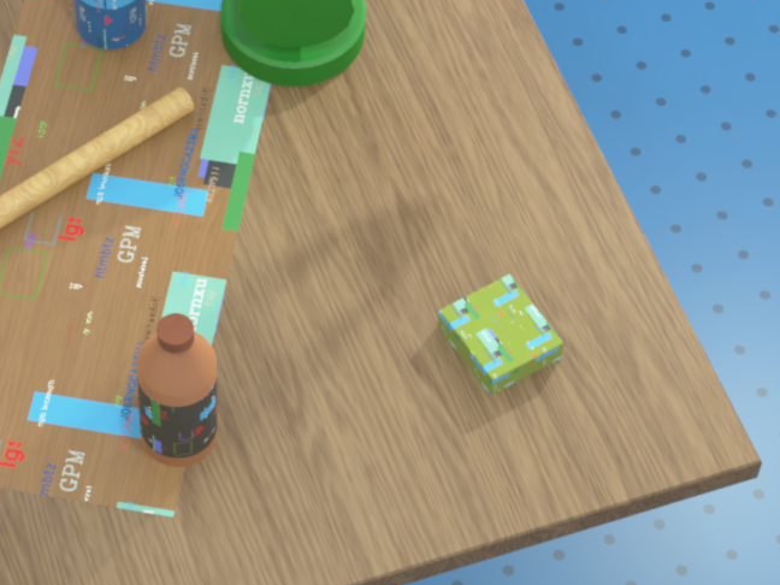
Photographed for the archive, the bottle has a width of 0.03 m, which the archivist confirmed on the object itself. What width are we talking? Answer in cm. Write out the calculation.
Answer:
Physical span = 3.0 cm (from the question)
No estimate is needed, so the answer is 3.0 cm.
